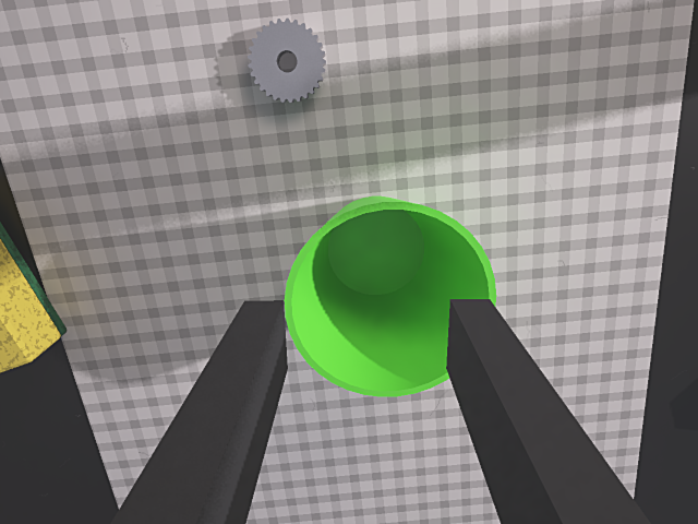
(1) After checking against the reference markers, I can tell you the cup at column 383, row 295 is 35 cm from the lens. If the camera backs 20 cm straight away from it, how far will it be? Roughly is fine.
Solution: That would be 55 cm.
